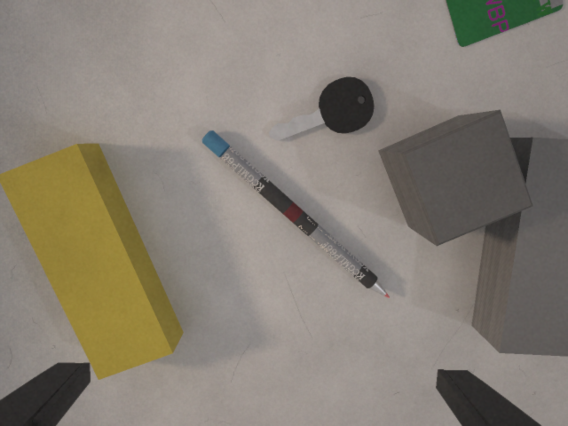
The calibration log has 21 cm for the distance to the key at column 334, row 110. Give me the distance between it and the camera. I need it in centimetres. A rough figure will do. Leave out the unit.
21
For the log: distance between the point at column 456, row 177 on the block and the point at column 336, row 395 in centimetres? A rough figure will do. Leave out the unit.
14
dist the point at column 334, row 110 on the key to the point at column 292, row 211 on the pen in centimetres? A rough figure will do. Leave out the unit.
6
